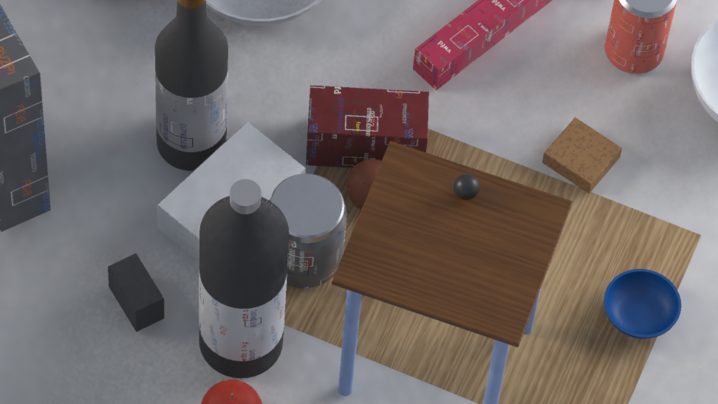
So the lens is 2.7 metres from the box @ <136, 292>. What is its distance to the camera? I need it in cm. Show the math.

Depth = 270.0 cm (as stated)
No estimate is needed, so the answer is 270.0 cm.
